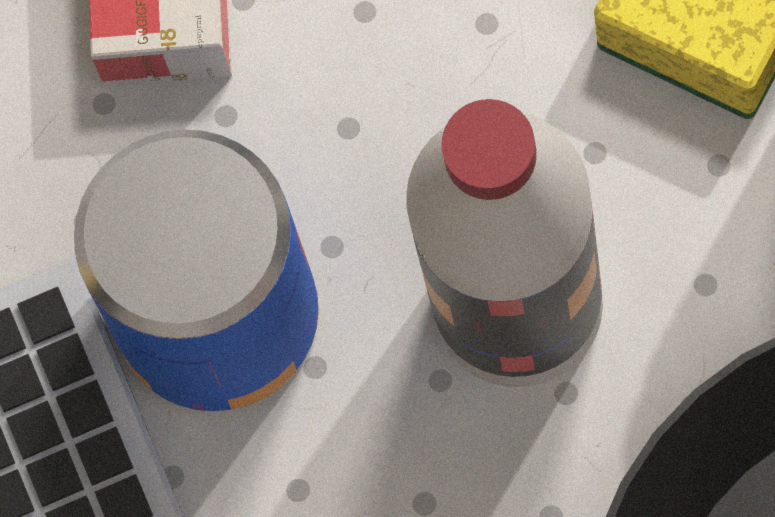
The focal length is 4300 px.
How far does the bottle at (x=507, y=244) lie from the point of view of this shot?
141 cm
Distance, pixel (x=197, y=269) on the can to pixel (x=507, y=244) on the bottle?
12 cm
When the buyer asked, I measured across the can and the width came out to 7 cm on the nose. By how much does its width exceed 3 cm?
4 cm
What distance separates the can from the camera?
142 cm
